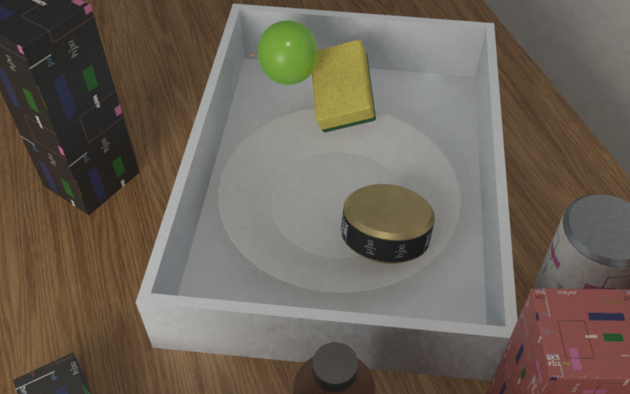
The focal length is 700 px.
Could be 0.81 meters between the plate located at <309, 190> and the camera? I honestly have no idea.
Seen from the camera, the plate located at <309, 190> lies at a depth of 0.723 meters.
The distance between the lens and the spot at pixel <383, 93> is 0.823 meters.
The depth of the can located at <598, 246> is 0.551 meters.
